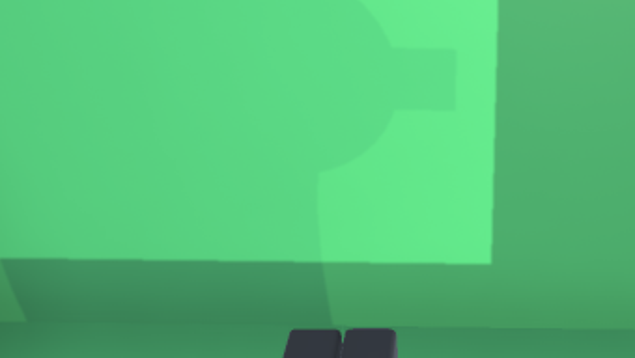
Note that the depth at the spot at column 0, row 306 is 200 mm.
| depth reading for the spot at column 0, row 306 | 200 mm |
